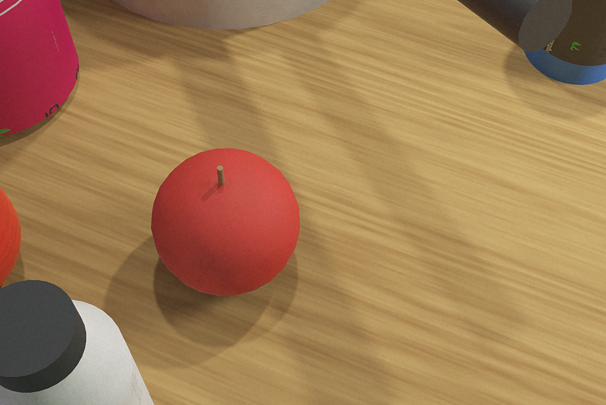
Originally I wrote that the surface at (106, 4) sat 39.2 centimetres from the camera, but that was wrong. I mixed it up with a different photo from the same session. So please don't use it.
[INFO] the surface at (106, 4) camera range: 43 centimetres.
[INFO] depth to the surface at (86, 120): 38.1 centimetres.
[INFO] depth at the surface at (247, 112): 38.7 centimetres.
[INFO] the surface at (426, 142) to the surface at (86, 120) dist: 17.9 centimetres.
